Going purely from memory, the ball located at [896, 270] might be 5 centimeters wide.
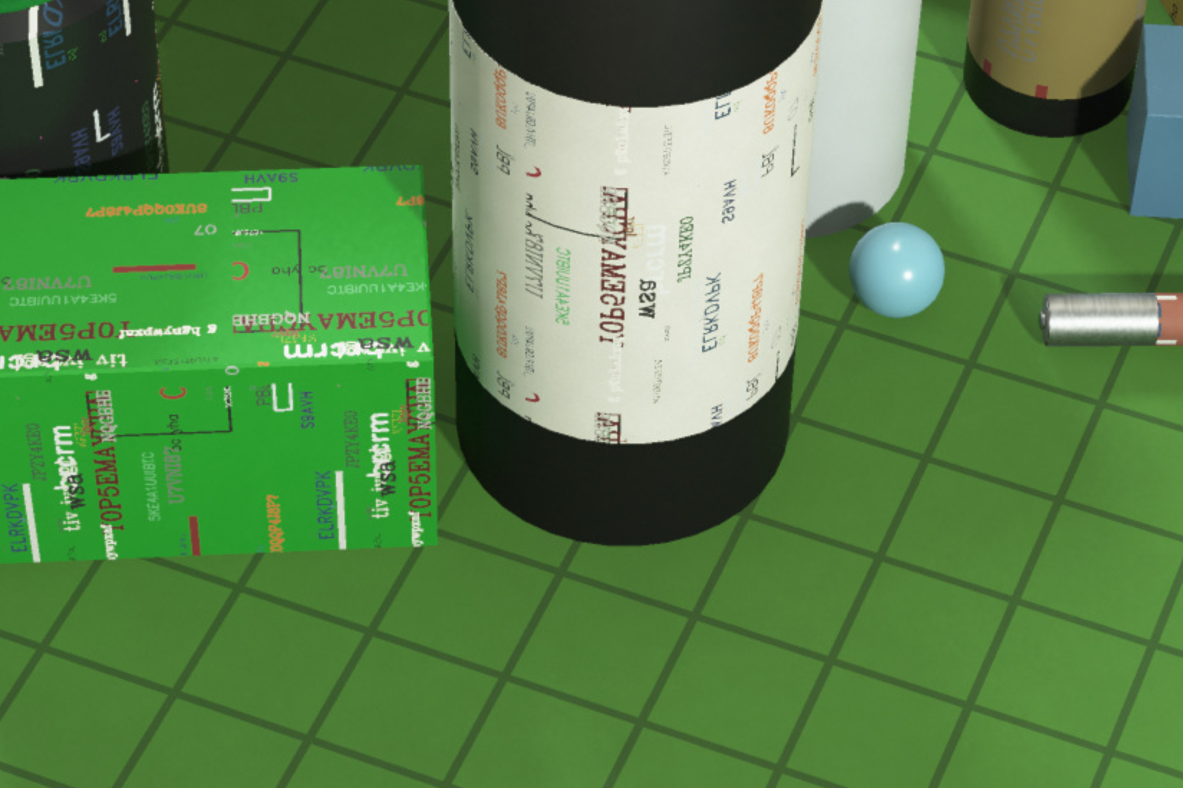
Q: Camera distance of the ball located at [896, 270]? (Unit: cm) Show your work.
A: Real size ~ 2.5 cm
Edge pixels: (863, 303), (929, 237)
Size in the image = sqrt((929 - 863)**2 + (303 - 237)**2) = 93 px
Focal length ~ 3890 px
Depth = focal length * real size / size in the image = 3890 * 2.5 / 93 = 104.6 cm
